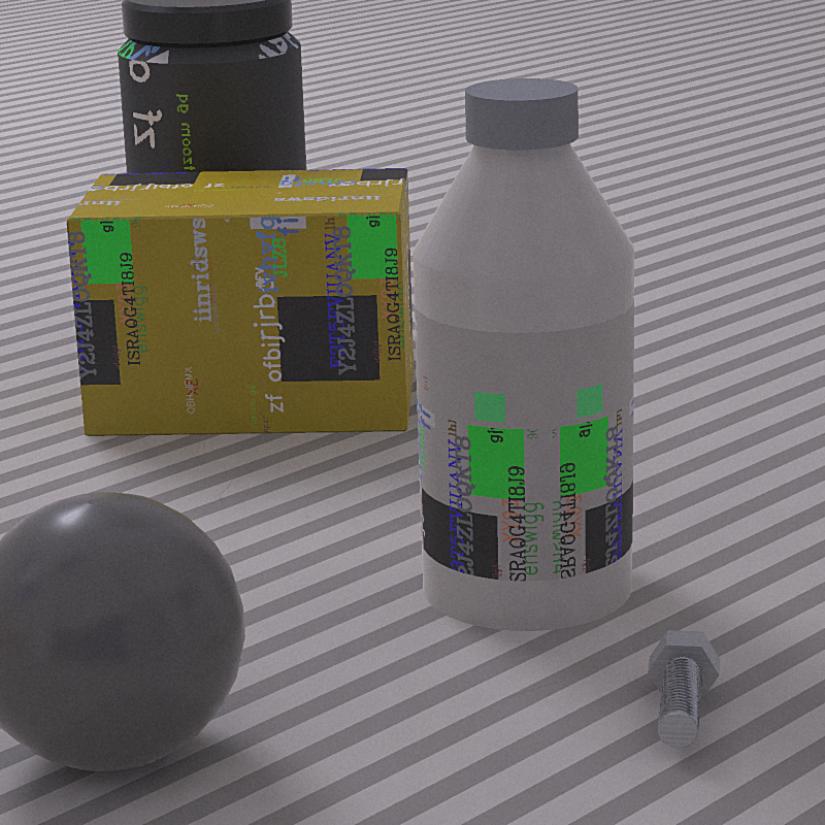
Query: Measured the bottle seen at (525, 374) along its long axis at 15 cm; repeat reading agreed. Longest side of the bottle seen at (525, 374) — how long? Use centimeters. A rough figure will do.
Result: Based on your figure, 15 cm.
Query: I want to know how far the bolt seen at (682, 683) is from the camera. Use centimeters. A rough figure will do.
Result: The camera is 53 cm from the bolt seen at (682, 683).
